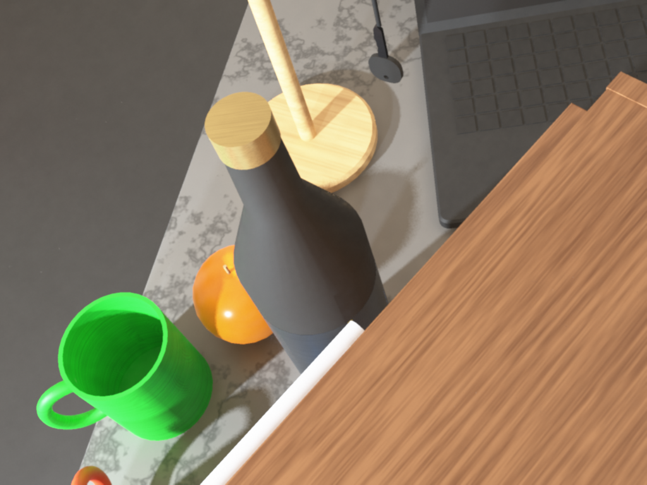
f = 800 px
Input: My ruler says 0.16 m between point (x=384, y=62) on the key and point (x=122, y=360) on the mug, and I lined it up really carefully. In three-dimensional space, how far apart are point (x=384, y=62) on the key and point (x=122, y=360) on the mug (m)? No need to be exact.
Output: 0.16 m
